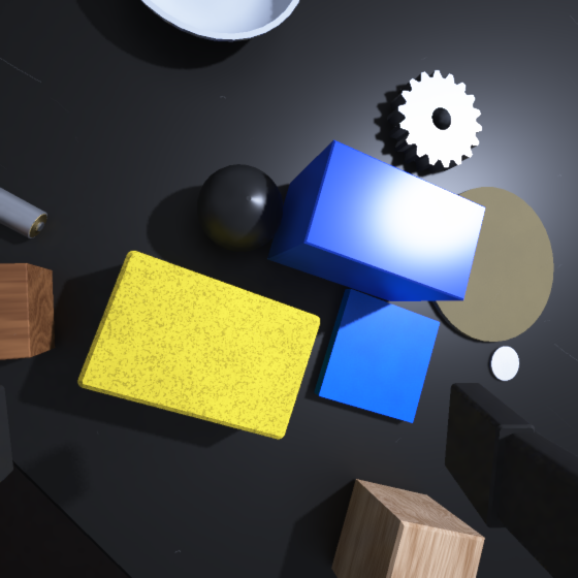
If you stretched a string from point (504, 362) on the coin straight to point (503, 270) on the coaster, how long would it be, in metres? approximately 0.061 m
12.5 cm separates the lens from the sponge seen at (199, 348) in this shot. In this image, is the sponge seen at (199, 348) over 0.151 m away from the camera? no
